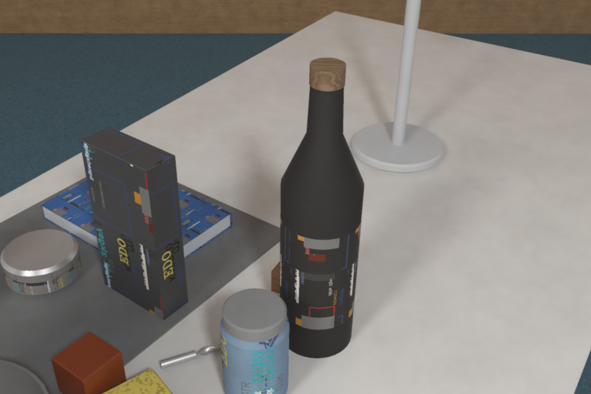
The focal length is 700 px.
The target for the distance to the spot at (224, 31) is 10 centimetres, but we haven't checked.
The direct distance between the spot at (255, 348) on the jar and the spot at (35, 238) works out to 34 centimetres.
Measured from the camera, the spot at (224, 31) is 348 centimetres away.
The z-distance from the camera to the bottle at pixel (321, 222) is 61 centimetres.
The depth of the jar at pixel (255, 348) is 60 centimetres.
